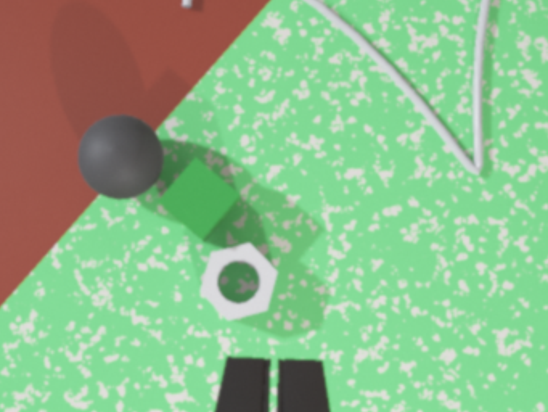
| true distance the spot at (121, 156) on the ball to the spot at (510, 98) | 0.196 m |
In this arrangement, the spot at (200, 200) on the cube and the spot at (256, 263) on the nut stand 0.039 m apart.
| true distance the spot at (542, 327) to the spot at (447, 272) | 0.052 m |
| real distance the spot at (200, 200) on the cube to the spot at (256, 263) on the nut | 0.039 m |
